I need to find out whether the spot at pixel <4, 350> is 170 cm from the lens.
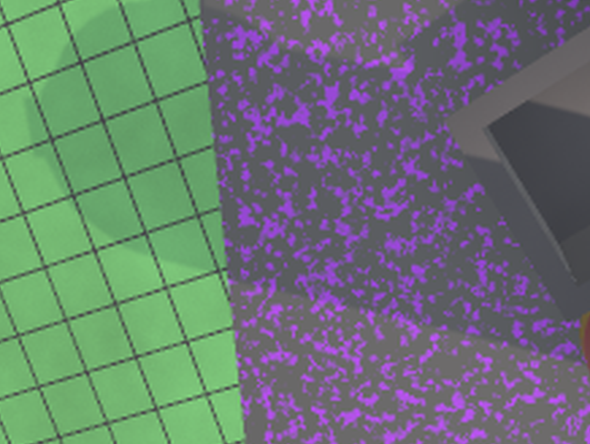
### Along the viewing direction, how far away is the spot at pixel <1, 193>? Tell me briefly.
Around 34.2 cm.

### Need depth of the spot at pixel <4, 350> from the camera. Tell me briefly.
Roughly 35.2 cm.

